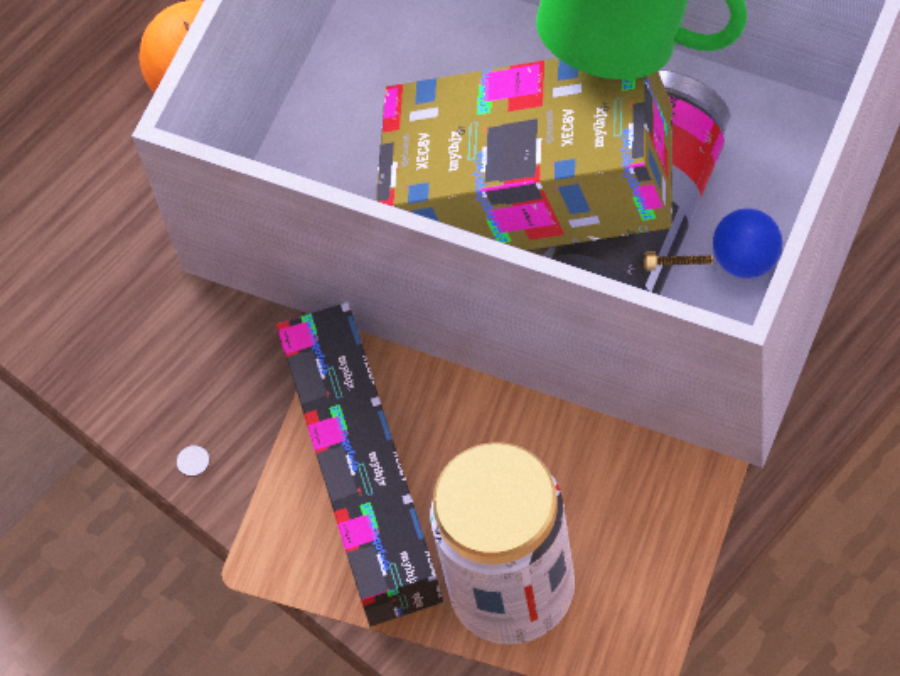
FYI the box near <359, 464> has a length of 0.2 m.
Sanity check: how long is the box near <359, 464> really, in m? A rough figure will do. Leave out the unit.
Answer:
0.2
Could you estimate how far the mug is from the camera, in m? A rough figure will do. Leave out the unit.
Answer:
1.8
